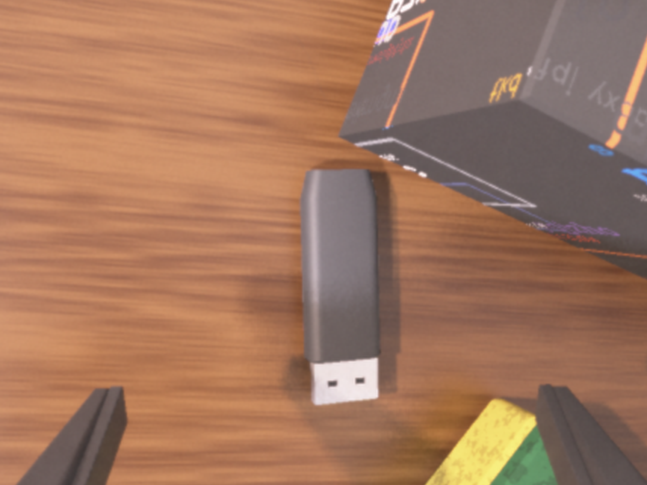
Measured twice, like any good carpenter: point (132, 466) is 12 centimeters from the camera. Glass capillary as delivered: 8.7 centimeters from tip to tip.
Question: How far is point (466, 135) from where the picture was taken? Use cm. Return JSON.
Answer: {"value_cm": 9.3}

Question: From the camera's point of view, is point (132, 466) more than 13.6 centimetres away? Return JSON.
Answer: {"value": false}

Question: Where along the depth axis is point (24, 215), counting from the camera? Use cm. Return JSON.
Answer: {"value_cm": 11.3}

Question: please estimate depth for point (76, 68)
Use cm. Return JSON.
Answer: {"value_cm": 11.4}

